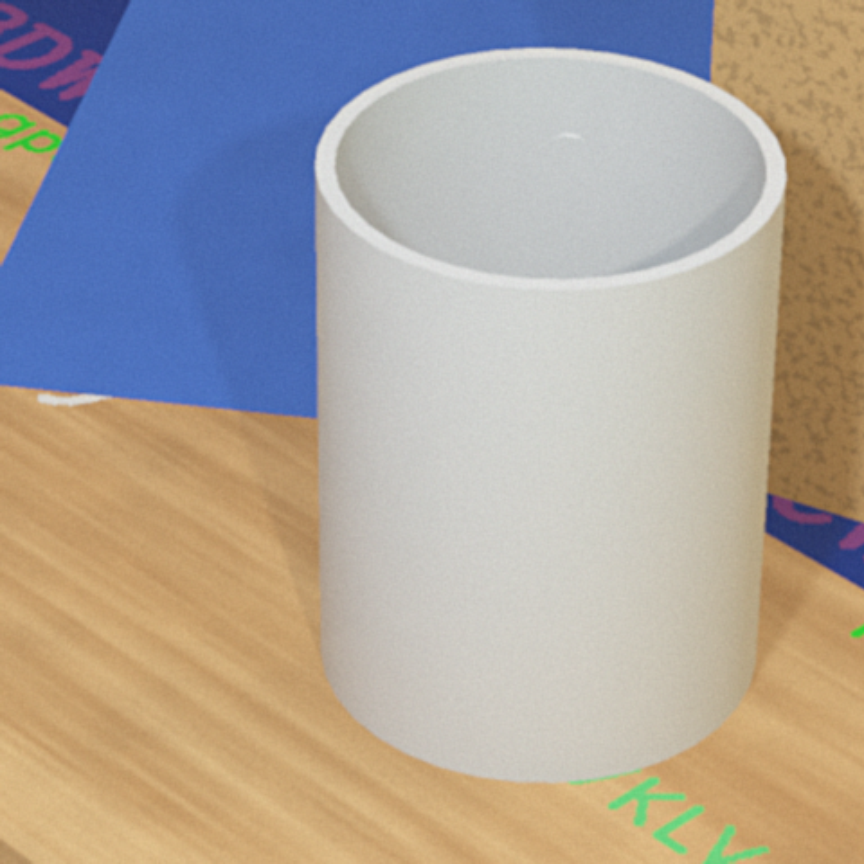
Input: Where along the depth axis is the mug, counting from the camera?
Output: 670 millimeters.
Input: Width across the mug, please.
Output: 74 millimeters.
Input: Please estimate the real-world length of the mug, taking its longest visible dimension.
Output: 123 millimeters.
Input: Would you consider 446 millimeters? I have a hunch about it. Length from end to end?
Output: 123 millimeters.
